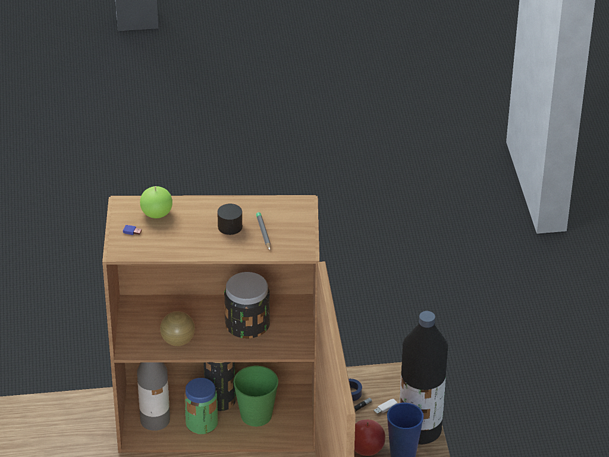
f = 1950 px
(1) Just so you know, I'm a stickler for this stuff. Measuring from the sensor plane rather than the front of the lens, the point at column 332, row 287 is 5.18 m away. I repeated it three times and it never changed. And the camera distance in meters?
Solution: 5.18 m
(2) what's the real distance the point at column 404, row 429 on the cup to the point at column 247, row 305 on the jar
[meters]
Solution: around 0.4 m
